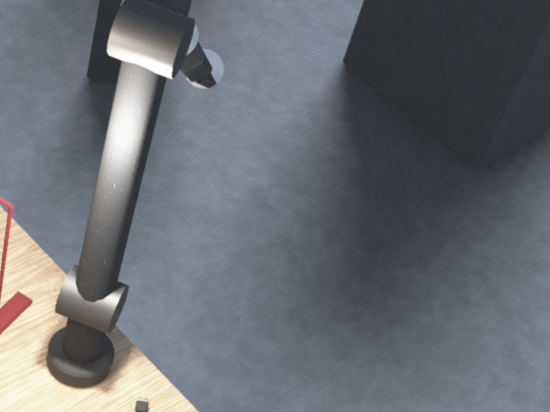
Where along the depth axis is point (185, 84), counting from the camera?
around 3.6 metres
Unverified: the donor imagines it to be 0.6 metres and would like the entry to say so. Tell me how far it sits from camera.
around 3.6 metres
